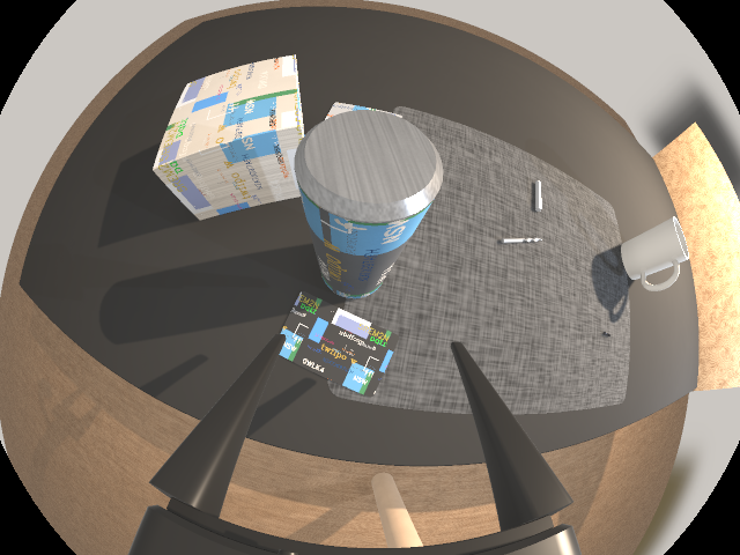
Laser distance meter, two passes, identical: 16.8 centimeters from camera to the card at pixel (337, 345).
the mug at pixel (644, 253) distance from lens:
19 centimeters.
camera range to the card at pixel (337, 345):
16.8 centimeters.
